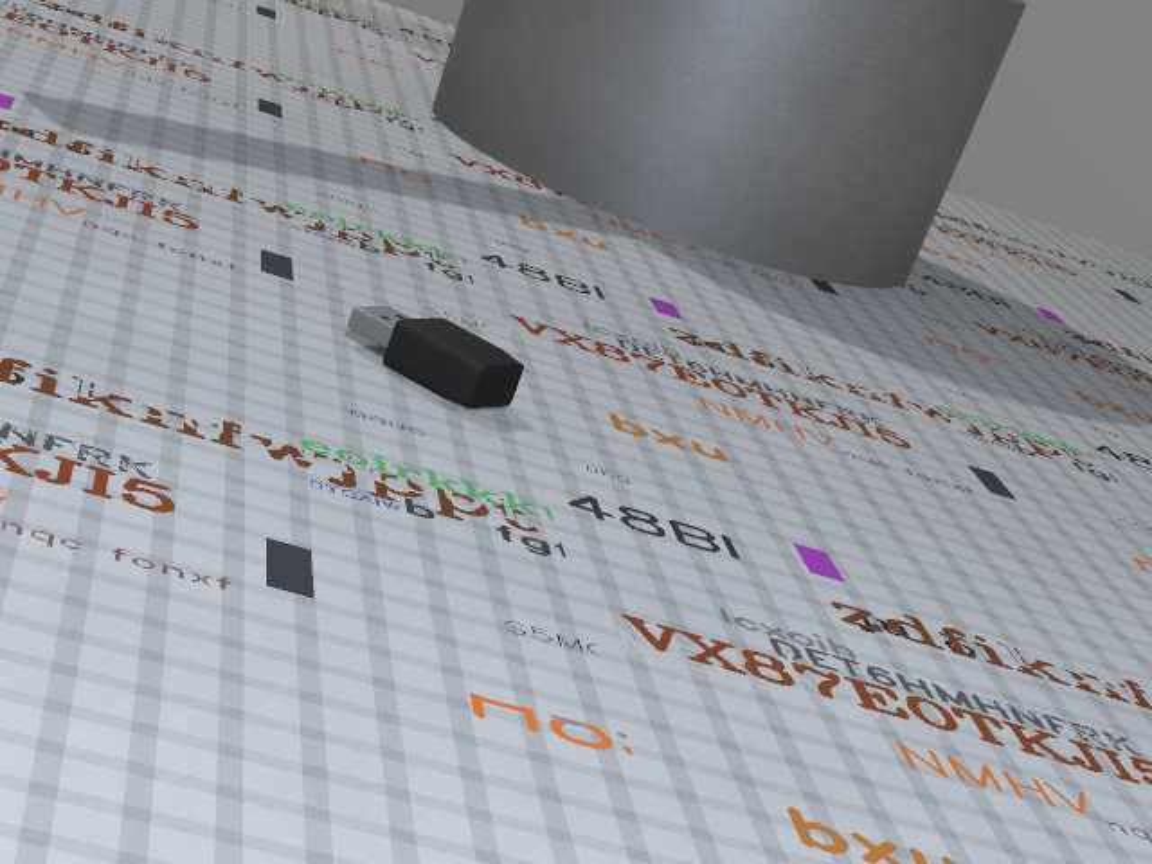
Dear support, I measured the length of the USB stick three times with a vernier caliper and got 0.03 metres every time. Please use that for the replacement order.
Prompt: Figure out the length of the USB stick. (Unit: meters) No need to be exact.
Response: 0.03 metres.

